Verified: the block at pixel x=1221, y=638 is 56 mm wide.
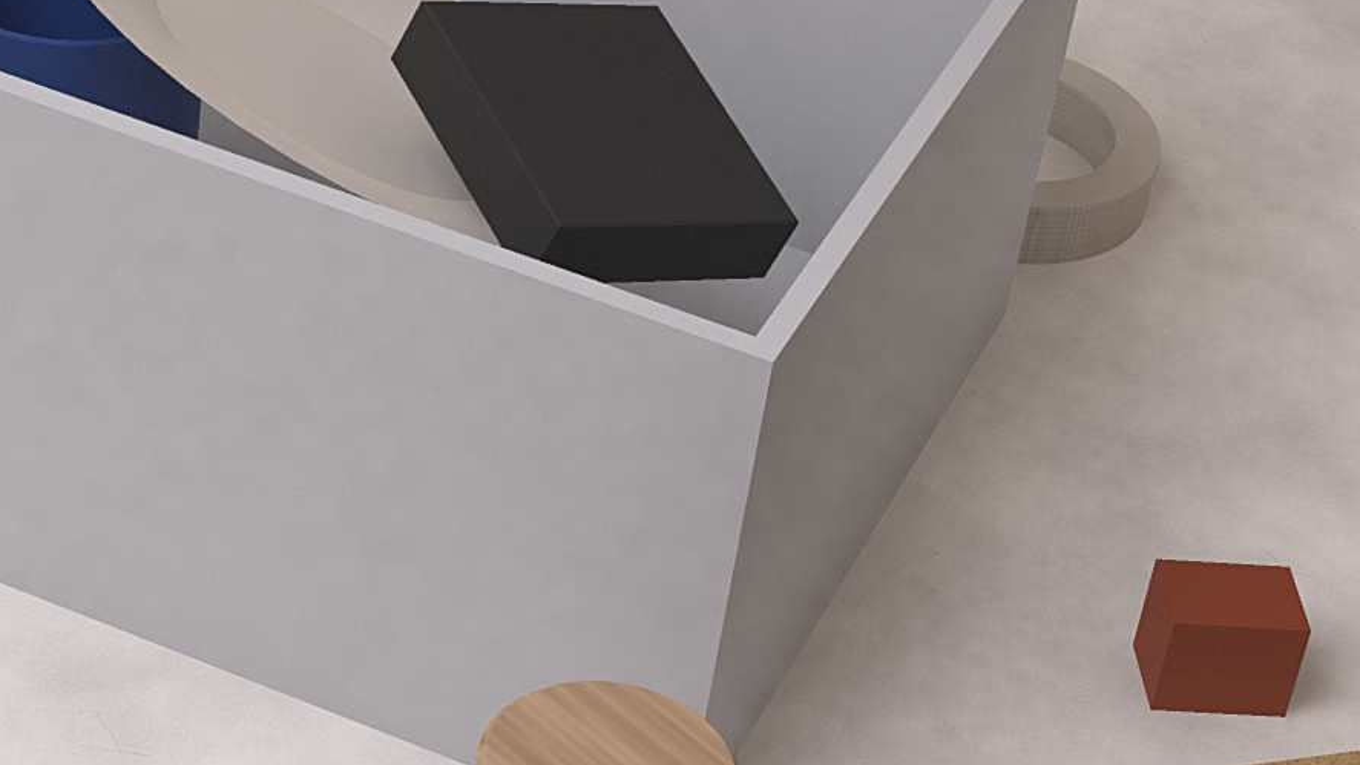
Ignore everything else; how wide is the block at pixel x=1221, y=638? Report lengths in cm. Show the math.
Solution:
Physical span = 5.6 cm (from the question)
There's nothing to calculate: the width is 5.6 cm.
